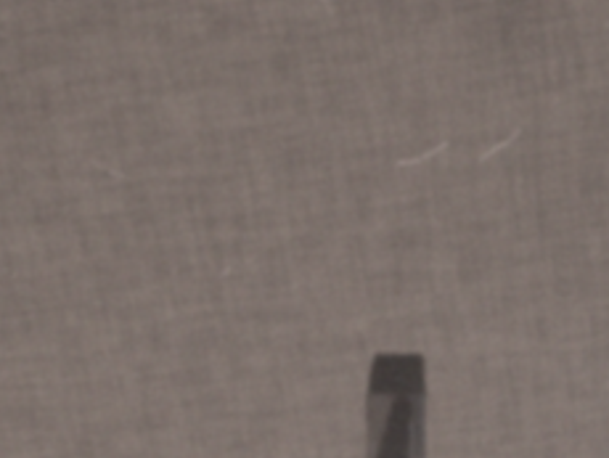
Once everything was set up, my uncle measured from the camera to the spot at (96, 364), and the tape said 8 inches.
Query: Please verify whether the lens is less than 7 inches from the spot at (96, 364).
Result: no
